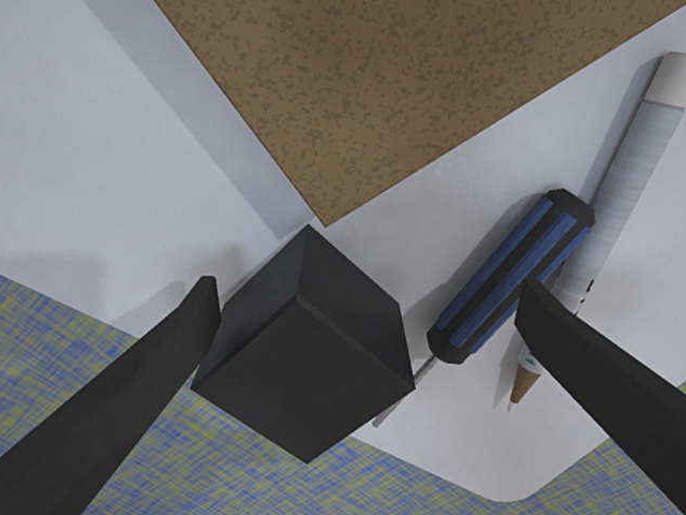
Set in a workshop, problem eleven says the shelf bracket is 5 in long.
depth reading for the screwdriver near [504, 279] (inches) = 6
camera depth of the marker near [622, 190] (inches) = 6
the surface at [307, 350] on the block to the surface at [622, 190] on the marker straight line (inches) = 4
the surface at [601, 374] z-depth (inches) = 4
